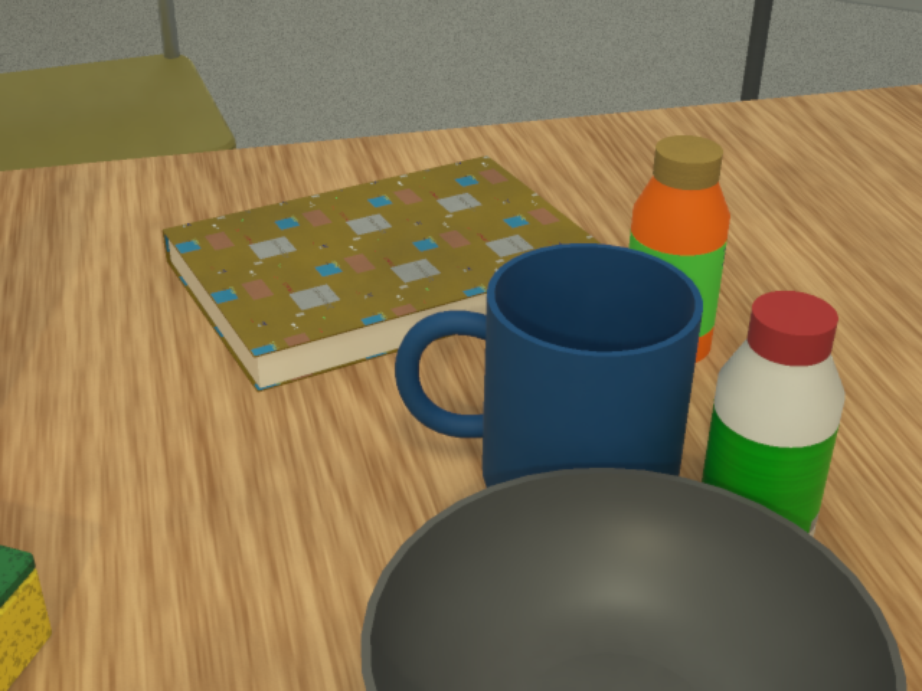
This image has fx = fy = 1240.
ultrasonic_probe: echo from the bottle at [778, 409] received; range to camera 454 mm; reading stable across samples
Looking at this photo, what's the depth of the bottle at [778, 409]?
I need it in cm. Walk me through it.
Depth ≈ 45.4 cm (from the question)
Answer: 45.4 cm
